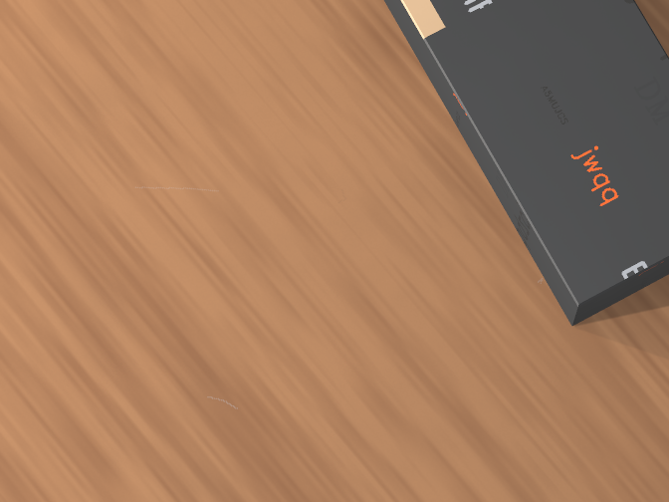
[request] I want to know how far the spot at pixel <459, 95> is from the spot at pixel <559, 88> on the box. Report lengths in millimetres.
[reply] Between the spot at pixel <559, 88> on the box and the spot at pixel <459, 95>, the distance is 45 mm.
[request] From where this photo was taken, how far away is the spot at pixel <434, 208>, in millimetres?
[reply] The depth of the spot at pixel <434, 208> is 1222 mm.
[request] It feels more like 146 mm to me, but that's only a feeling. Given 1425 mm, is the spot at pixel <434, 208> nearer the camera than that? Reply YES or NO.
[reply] YES.
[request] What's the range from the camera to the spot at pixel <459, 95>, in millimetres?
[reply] Along the camera's viewing axis, the spot at pixel <459, 95> is 1193 mm out.
